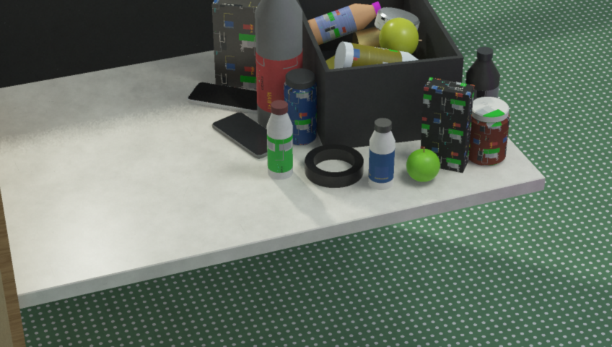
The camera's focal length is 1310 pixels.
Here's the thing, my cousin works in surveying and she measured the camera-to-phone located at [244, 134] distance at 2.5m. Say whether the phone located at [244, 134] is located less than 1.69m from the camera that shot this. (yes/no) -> no
